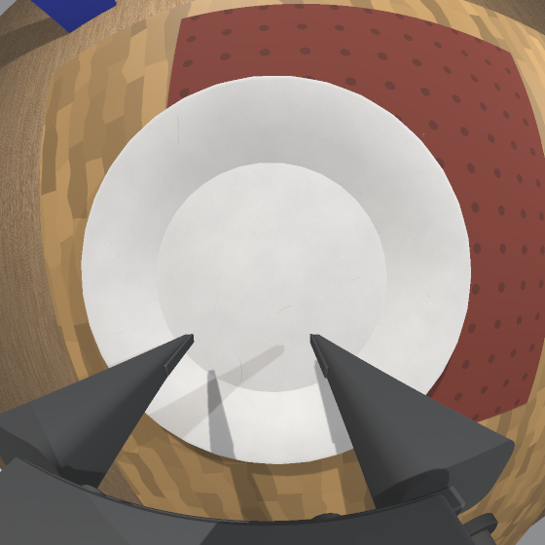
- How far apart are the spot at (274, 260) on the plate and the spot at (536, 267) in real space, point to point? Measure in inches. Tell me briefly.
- About 8.1 inches.
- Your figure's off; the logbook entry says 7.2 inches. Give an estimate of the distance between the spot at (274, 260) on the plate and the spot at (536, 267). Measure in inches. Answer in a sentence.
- It's 7.2 inches.
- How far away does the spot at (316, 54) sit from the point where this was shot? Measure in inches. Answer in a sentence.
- The depth is 4.6 inches.
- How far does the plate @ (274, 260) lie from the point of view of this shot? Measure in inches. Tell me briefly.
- 5 inches from the camera.
